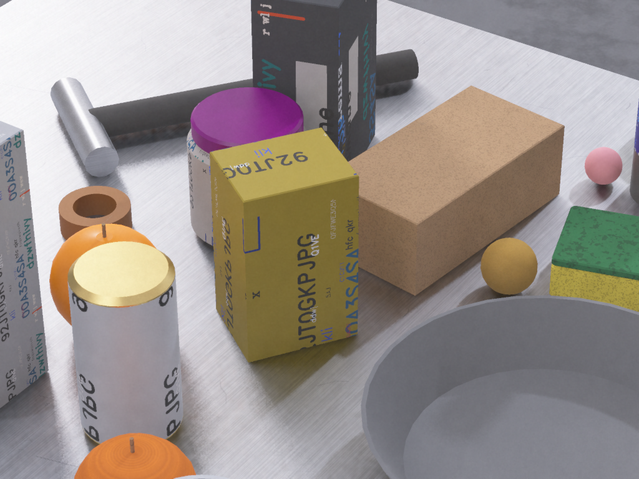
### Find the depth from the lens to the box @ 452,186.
1.41 metres

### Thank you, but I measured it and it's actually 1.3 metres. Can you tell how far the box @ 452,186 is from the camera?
1.3 metres

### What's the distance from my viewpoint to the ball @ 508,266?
1.28 metres

